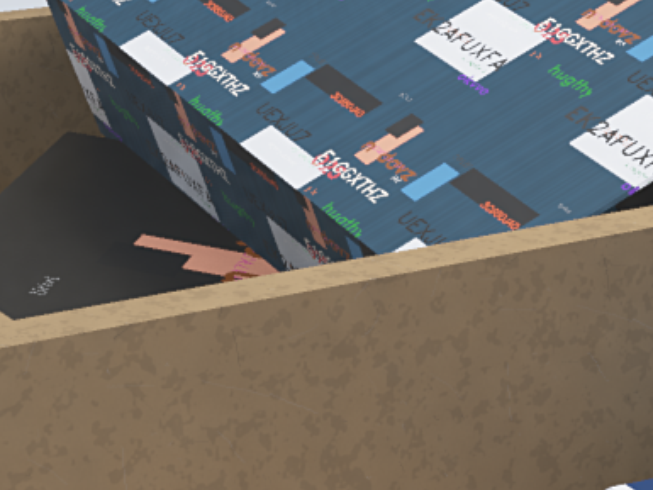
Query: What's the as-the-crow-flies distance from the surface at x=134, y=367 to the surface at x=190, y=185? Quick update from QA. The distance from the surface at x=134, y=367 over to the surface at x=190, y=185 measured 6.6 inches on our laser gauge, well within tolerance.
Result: 6.6 inches
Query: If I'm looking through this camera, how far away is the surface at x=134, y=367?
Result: 12.7 inches
